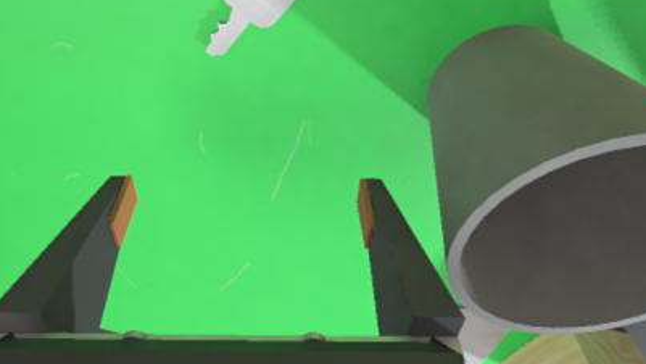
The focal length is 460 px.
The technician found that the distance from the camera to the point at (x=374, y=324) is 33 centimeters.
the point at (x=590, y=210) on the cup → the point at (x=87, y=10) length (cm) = 20.9
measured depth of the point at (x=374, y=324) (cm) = 33
